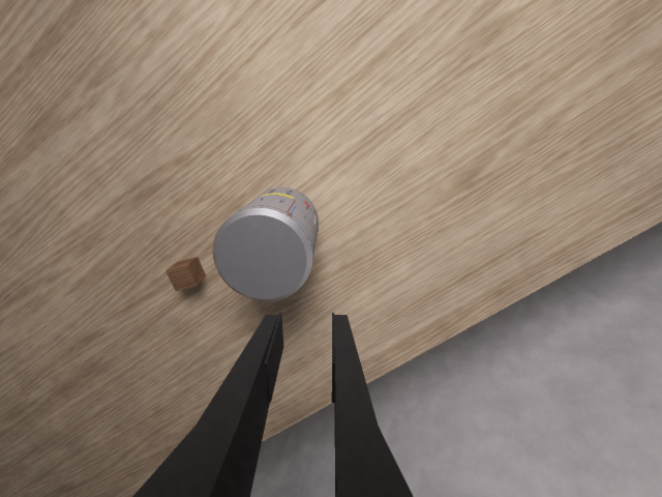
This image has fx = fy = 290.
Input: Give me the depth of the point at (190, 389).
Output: Approximately 398 mm.
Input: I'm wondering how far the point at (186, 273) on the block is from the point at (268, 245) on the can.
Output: Approximately 151 mm.
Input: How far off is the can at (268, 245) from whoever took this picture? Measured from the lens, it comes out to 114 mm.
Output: 114 mm.
